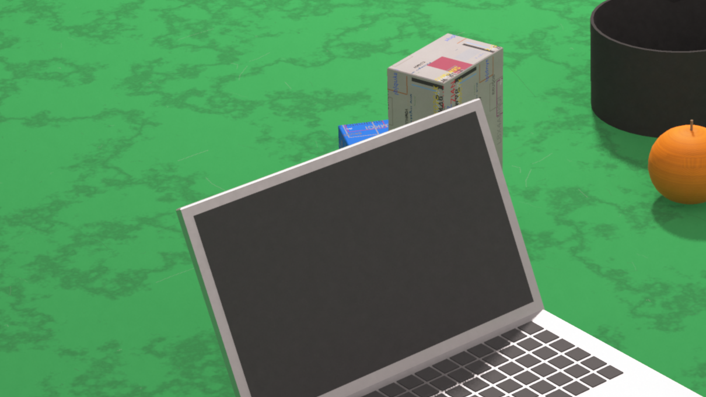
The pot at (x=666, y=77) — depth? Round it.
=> 7 feet
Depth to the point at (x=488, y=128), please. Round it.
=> 6 feet
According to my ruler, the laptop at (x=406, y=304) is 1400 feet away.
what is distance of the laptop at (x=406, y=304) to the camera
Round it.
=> Roughly 6 feet. The 1400 feet figure must have the wrong number or unit.
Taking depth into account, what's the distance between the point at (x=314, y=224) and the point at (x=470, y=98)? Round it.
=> 1 foot
